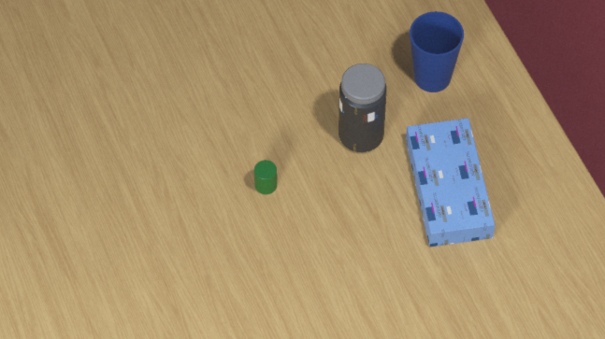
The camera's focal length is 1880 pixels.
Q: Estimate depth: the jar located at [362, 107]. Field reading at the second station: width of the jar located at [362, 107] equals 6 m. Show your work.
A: 6 m can't be right, so I'll go by the picture.
Real span ≈ 6.1 cm
Edges: (340, 107), (384, 108)
Apparent span = sqrt((384 - 340)^2 + (108 - 107)^2) = 44 px
Distance = focal length * real span / apparent span = 1880 * 6.1 / 44 = 260.6 cm
